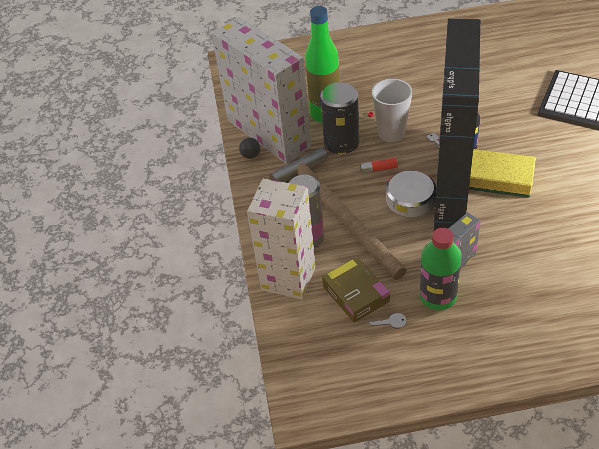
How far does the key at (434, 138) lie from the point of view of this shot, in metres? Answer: approximately 1.56 m
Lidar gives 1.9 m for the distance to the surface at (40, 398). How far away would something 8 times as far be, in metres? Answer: 15.2 m
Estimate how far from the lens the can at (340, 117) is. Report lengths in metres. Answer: approximately 1.37 m
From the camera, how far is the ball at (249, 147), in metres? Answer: approximately 1.42 m
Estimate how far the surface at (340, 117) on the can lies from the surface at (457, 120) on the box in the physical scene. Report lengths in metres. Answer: approximately 0.28 m
